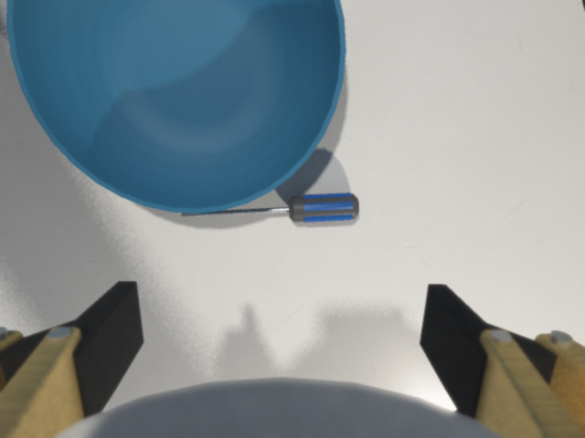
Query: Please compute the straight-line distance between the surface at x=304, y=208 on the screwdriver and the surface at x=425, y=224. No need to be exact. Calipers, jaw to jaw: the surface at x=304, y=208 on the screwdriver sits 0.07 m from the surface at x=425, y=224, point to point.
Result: 0.07 m.
